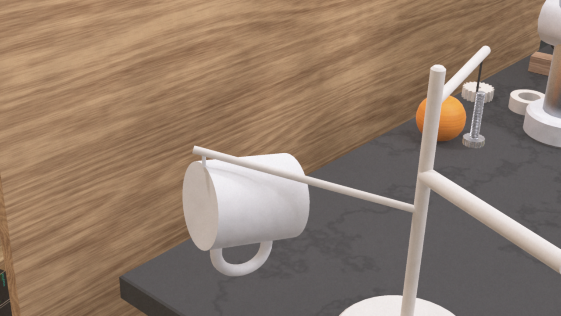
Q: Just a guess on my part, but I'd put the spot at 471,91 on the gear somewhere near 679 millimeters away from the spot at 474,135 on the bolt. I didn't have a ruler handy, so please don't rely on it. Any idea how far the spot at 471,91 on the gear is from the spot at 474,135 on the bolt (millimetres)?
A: About 508 millimeters
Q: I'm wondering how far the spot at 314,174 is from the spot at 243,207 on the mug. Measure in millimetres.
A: About 374 millimeters
